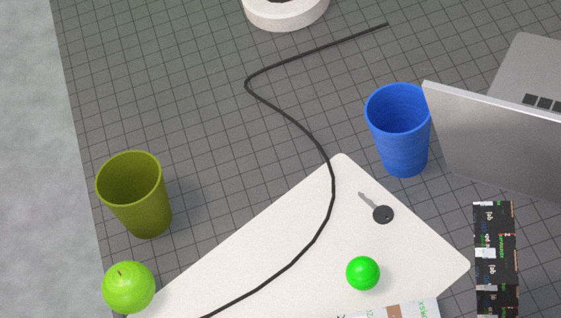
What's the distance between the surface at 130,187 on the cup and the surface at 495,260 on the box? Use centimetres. About 49.9 cm.
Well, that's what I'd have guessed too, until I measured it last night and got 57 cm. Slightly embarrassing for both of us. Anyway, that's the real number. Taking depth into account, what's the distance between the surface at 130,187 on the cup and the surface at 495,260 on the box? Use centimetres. 57 cm.
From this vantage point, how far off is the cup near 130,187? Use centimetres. About 139.4 cm.
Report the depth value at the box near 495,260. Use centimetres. About 104.5 cm.
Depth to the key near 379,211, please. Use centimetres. About 133.8 cm.
